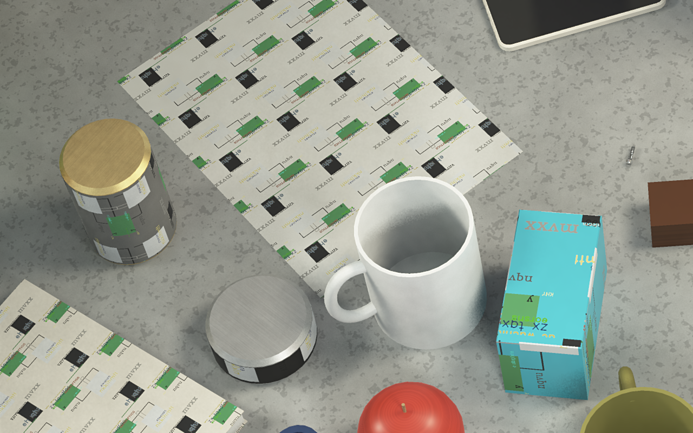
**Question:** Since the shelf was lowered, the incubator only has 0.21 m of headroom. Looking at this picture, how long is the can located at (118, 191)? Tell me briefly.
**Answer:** Around 0.13 m, longest side.

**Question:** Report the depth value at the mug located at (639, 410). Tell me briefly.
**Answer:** It's roughly 1.75 m from the lens.

